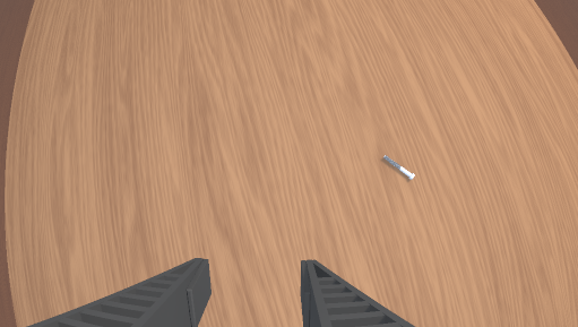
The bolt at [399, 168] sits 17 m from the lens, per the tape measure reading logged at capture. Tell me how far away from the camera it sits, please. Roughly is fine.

About 0.22 m, going by the photo. Is 17 m a typo?

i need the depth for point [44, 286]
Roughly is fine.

0.19 m

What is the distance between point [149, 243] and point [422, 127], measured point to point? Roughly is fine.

0.21 m

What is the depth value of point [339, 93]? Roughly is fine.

0.24 m

